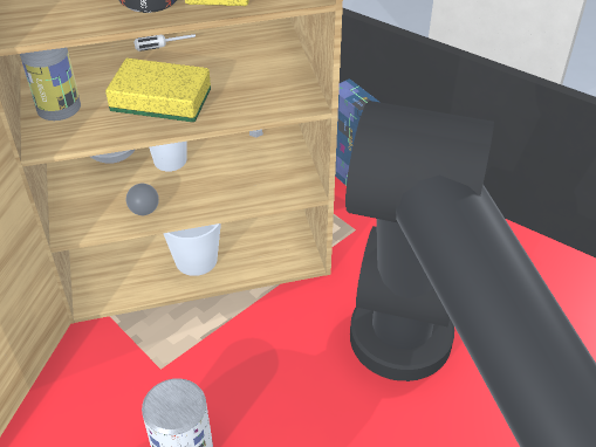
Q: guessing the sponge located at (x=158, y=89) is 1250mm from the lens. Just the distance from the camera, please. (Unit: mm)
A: 960mm
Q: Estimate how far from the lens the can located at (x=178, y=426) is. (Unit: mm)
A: 901mm
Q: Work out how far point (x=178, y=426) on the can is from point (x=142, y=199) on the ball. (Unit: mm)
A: 300mm
